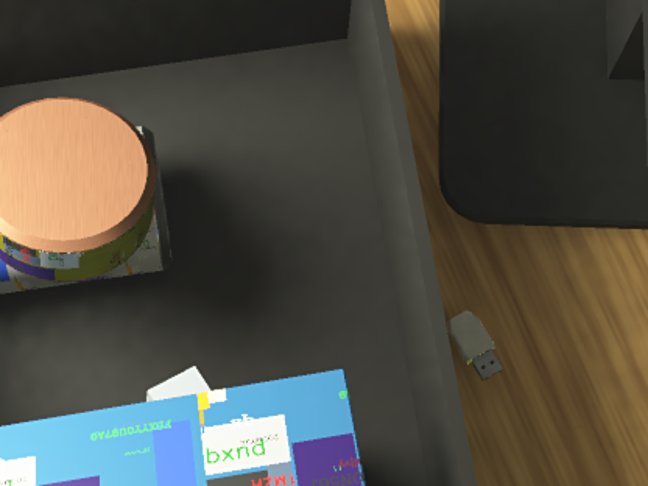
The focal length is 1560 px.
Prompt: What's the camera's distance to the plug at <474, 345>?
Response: 0.809 meters.

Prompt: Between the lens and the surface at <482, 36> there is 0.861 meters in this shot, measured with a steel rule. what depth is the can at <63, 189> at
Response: 0.709 meters.

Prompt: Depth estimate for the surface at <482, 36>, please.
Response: 0.861 meters.

